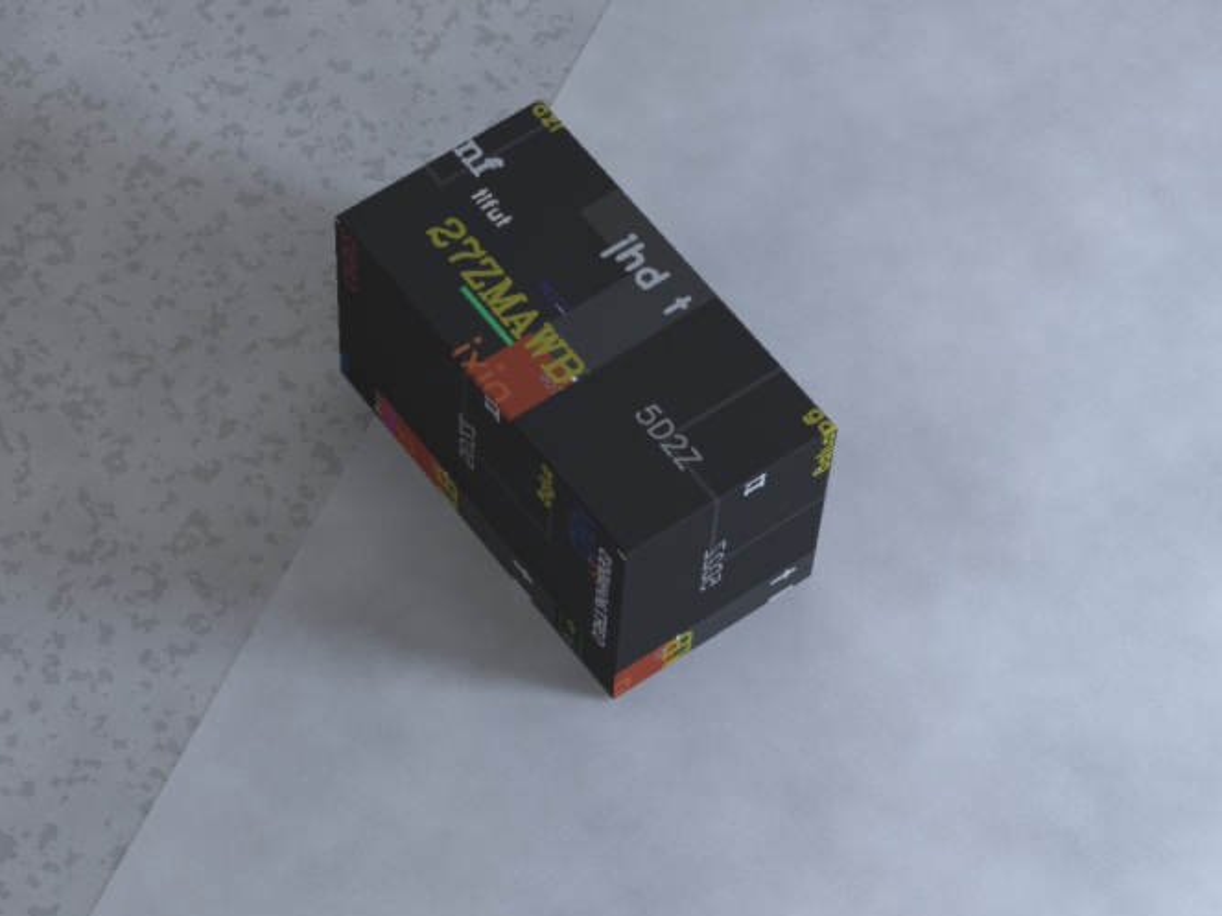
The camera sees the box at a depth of 92cm.
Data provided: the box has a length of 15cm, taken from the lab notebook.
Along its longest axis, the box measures 15cm.
